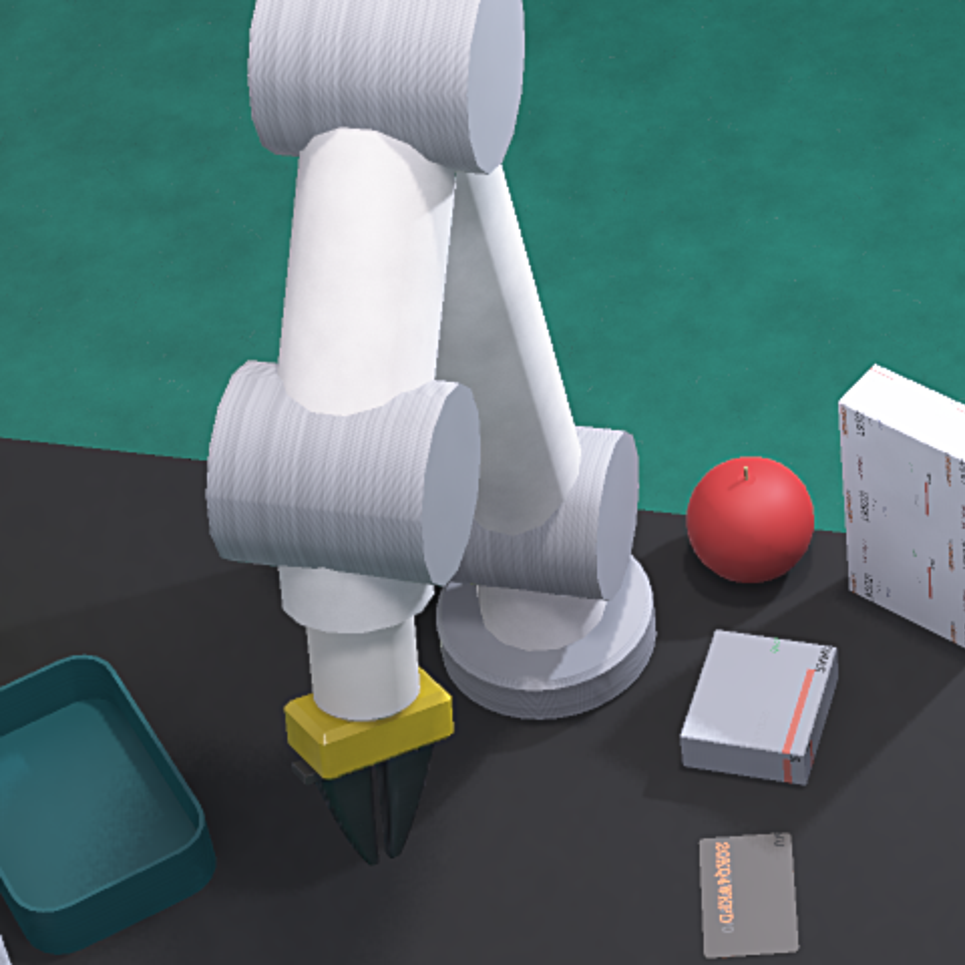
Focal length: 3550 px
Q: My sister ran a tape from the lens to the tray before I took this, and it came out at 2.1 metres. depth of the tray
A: 2.1 metres
